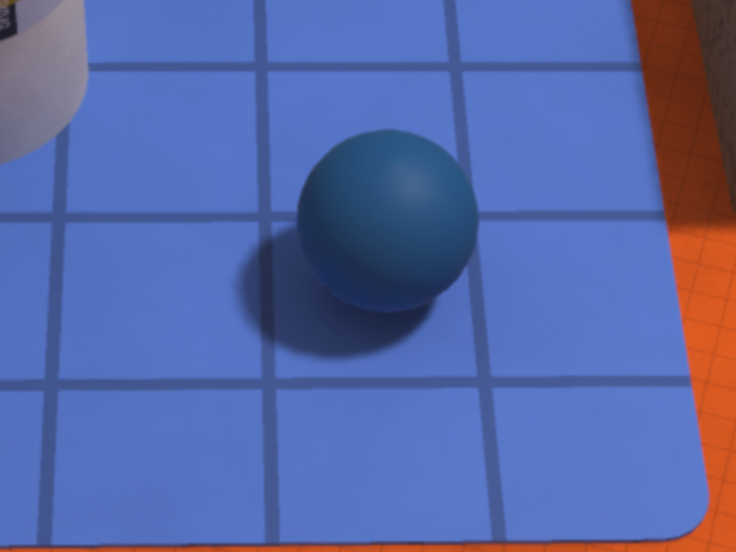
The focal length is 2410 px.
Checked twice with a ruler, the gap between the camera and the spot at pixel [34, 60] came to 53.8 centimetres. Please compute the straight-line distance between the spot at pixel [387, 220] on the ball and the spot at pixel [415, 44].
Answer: 9.3 centimetres
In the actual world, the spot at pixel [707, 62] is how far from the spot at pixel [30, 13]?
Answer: 16.6 centimetres
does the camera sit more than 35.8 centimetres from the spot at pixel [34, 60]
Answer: yes
